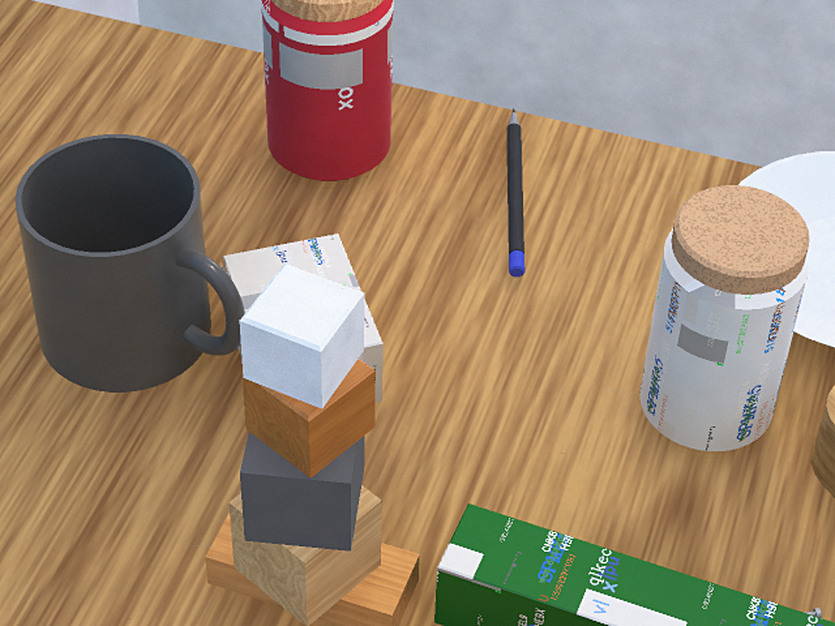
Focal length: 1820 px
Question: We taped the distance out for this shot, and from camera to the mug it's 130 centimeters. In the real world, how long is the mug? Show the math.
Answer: Depth ~ 130.0 cm (as stated)
Endpoints: (75, 140), (162, 383)
Size in pixels = sqrt((162 - 75)**2 + (383 - 140)**2) = 258 px
True size = depth * size in pixels / focal length = 130.0 * 258 / 1820 = 18.4 cm
